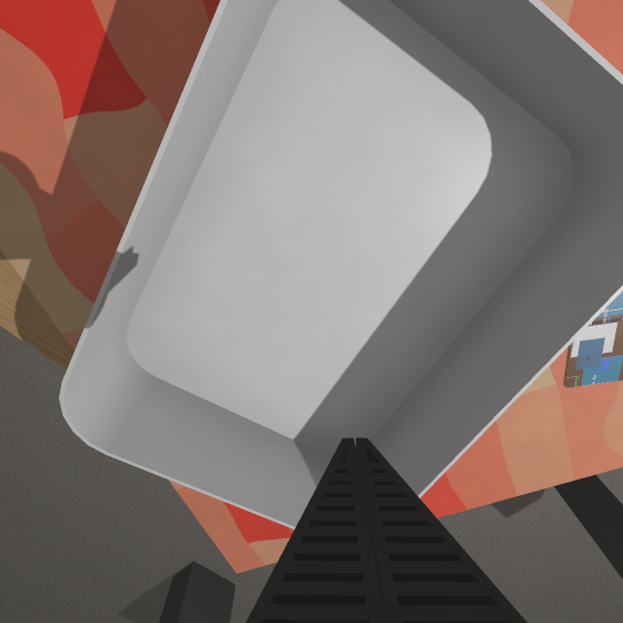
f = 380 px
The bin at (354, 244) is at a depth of 24.5 cm.
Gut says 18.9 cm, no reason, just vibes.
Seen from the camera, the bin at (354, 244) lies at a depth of 24.5 cm.
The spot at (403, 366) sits 28.2 cm from the camera.
